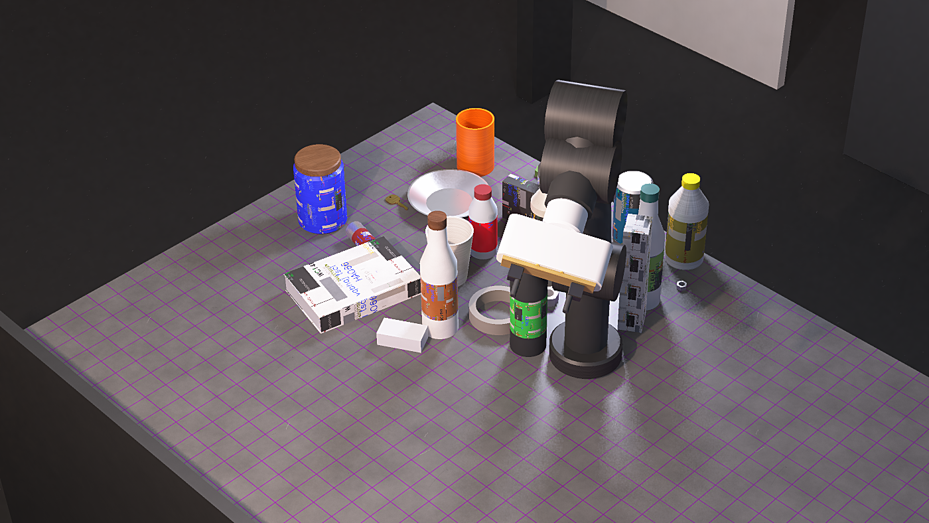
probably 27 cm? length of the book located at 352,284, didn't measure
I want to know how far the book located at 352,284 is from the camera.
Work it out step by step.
Physical size ≈ 20.1 cm
Endpoints: (298, 305), (408, 262)
Size in the image = √((408 − 298)² + (305 − 262)²) = 118 px
Focal length ≈ 1650 px
Distance from the camera = focal length × physical size / size in the image = 1650 × 20.1 / 118 = 281.1 cm
